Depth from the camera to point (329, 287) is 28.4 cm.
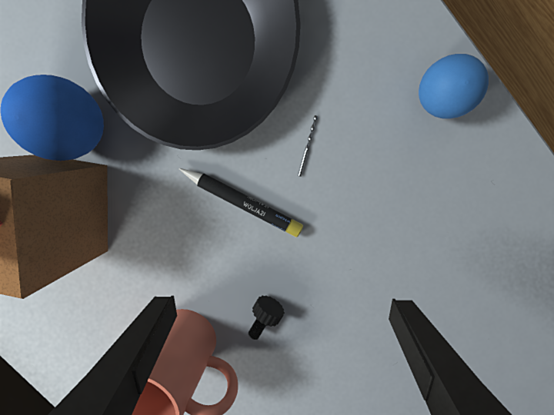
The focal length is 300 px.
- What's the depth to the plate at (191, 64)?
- 24.8 cm
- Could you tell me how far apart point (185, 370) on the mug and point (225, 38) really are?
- 27.5 cm
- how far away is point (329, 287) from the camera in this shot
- 28.4 cm
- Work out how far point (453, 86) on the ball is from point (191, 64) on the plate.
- 19.7 cm
